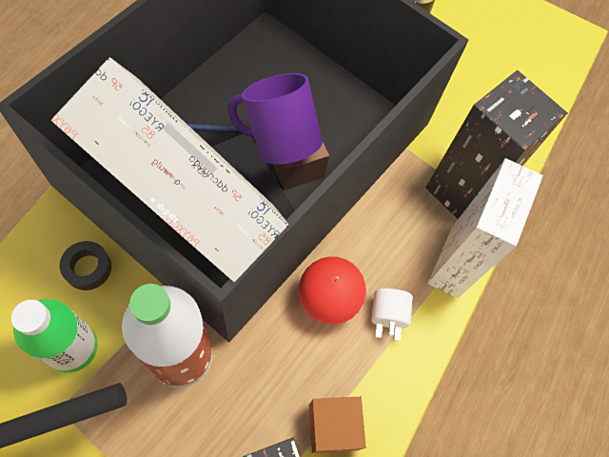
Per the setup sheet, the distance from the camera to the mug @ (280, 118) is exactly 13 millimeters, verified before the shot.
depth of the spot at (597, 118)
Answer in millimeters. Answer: Roughly 1657 millimeters.
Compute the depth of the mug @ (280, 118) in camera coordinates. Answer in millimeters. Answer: It looks closer to 626 millimeters, so I'd double-check that 13 millimeters.
